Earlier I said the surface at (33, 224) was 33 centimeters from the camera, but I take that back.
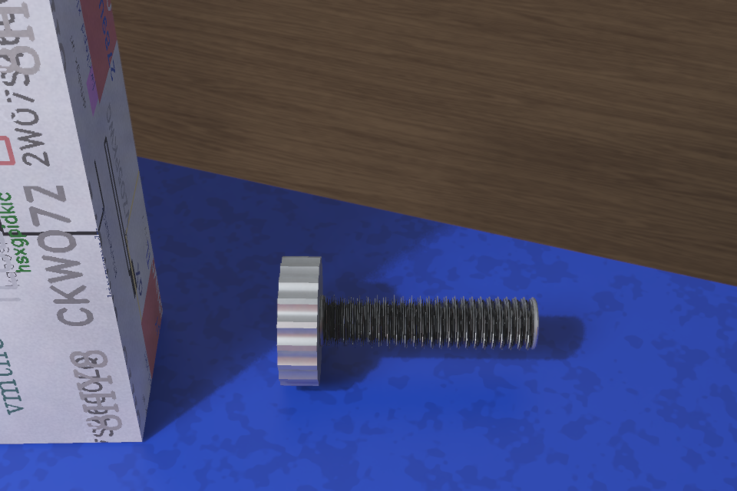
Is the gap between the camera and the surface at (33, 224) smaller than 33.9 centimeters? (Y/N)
Y
